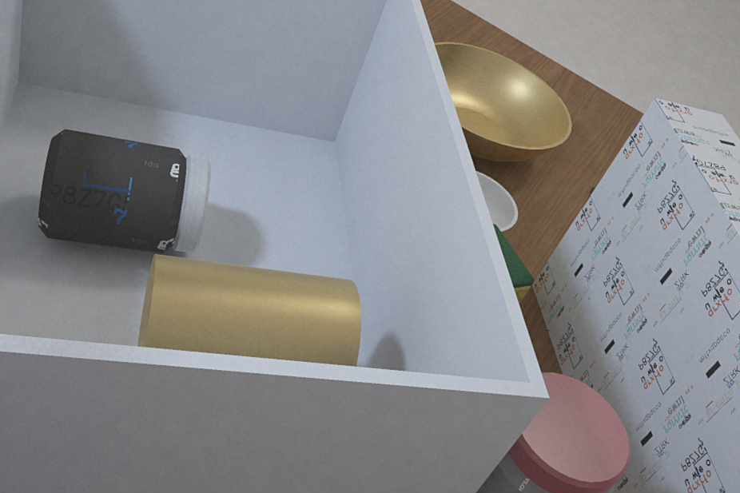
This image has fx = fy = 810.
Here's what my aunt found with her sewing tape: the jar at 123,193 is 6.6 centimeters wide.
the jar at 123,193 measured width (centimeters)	6.6
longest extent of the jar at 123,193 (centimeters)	9.4
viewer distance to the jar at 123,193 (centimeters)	48.4
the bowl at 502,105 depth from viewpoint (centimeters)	82.4
